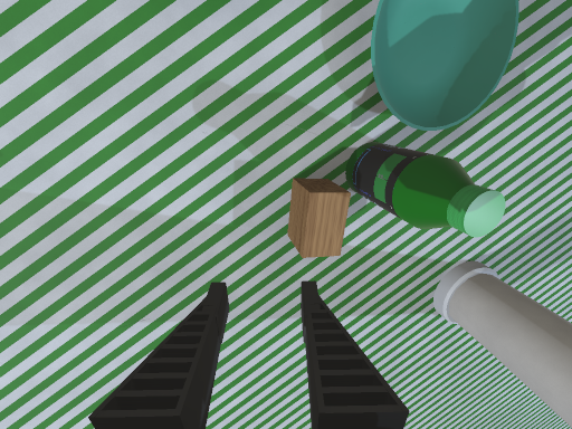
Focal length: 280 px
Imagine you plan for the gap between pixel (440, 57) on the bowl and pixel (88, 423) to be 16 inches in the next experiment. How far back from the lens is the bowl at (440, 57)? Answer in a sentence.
The bowl at (440, 57) sits 10.1 inches from the camera.
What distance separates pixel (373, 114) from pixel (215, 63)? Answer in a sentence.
The segment joining pixel (373, 114) and pixel (215, 63) has a length of 5.8 inches.
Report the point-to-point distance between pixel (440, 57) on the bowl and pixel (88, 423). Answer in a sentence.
A string stretched from pixel (440, 57) on the bowl to pixel (88, 423) would measure 20.3 inches.
